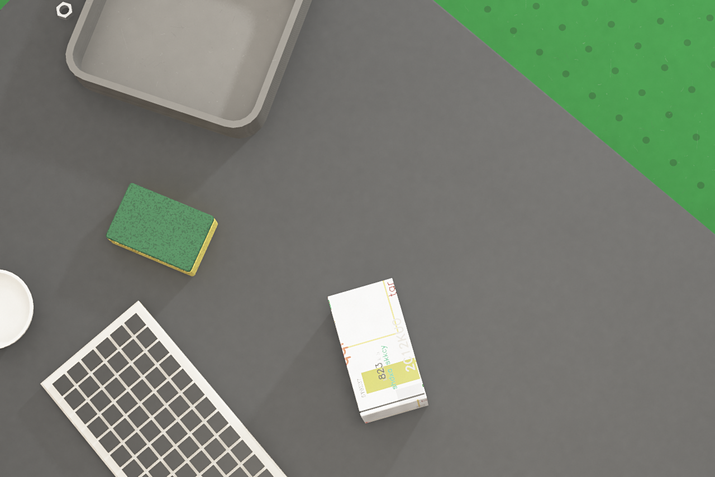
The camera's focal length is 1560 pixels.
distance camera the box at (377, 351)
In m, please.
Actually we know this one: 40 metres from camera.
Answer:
That 40 metres doesn't fit this picture. I'd estimate 1.51 metres.
